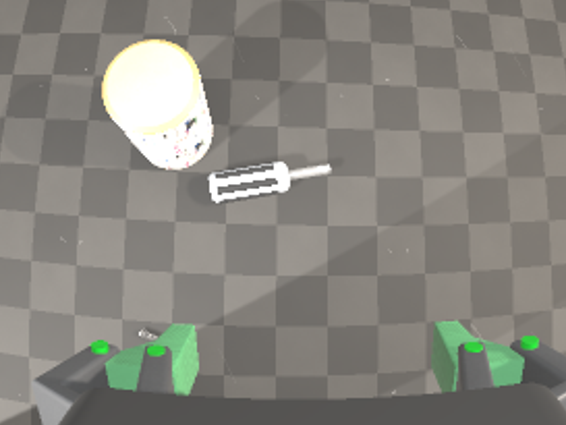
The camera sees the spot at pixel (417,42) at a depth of 0.465 m.
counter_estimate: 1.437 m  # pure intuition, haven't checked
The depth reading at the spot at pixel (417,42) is 0.465 m.
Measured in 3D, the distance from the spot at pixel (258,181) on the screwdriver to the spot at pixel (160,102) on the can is 0.12 m.
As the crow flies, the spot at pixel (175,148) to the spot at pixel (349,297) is 0.189 m.
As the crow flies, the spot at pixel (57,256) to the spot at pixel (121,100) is 0.178 m.
